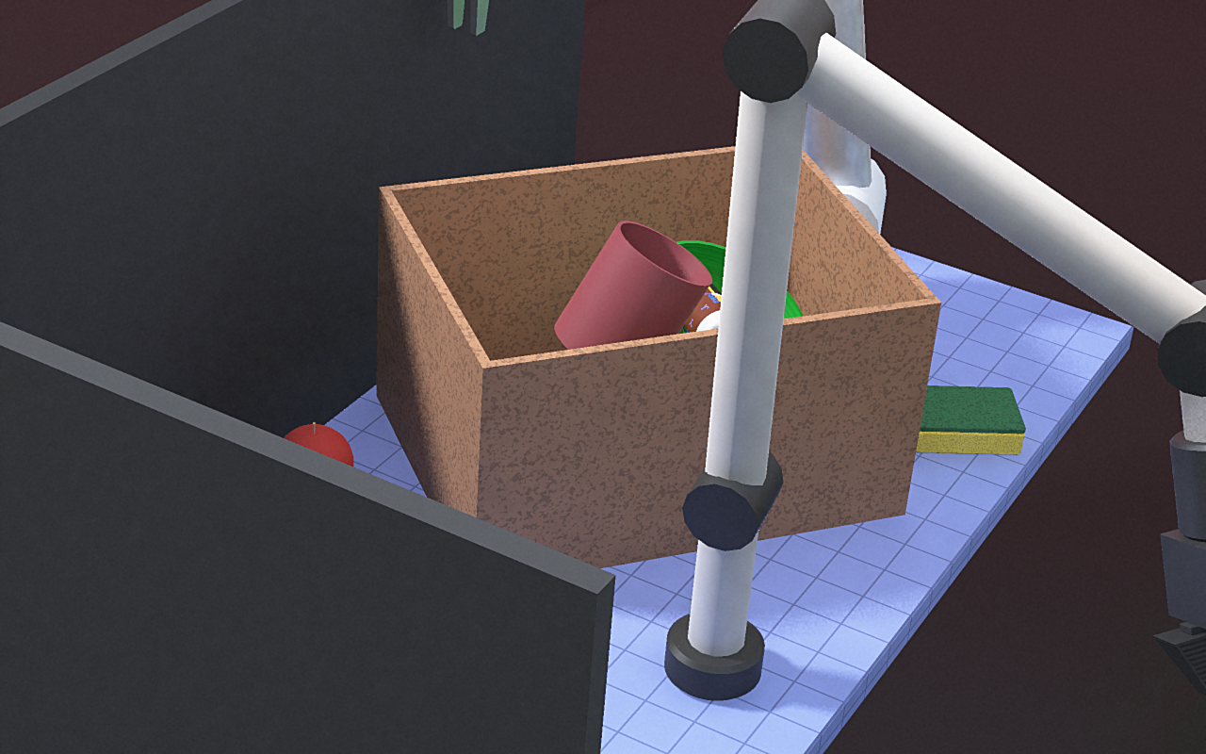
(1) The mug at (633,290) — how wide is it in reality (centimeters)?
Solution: 9 centimeters
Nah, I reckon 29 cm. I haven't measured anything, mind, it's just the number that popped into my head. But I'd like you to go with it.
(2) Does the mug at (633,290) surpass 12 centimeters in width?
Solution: no
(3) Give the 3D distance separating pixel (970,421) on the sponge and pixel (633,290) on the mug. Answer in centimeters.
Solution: 42 centimeters
